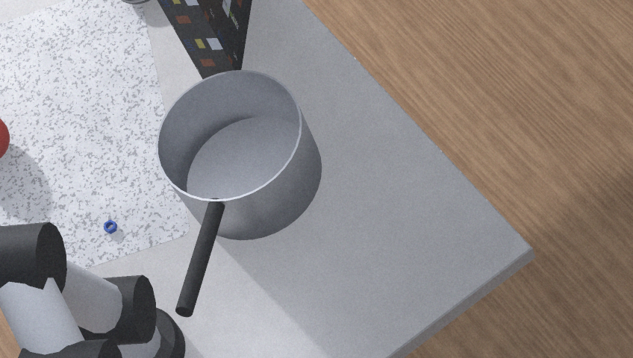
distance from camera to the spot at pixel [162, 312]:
220 cm.
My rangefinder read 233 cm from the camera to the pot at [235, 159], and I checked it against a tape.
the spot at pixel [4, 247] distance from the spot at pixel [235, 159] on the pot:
58 cm.
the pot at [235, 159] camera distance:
233 cm.
